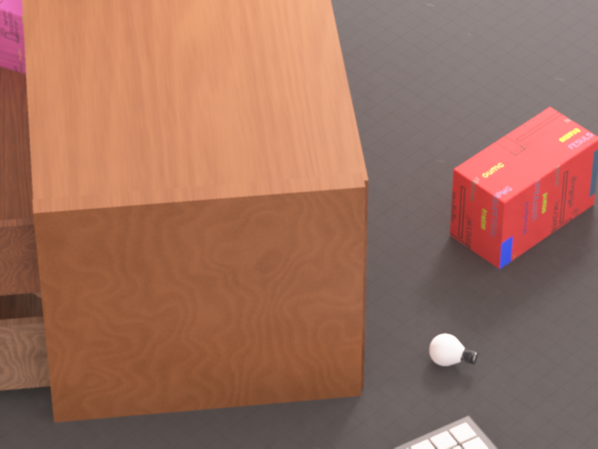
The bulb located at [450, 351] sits 2.11 metres from the camera.
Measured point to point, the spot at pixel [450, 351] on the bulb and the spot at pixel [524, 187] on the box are 0.17 metres apart.
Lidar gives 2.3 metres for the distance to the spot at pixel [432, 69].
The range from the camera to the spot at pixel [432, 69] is 2.3 metres.
